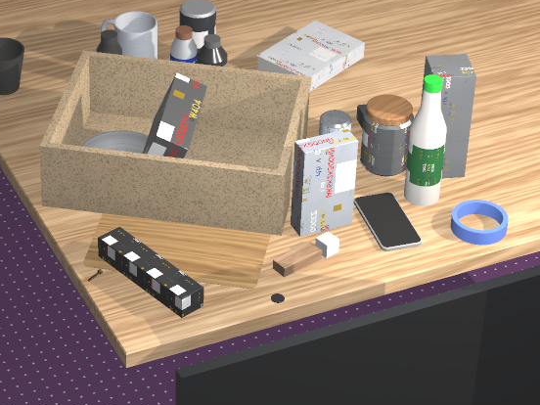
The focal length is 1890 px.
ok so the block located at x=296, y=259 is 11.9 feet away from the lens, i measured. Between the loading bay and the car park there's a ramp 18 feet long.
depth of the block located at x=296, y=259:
11.9 feet.
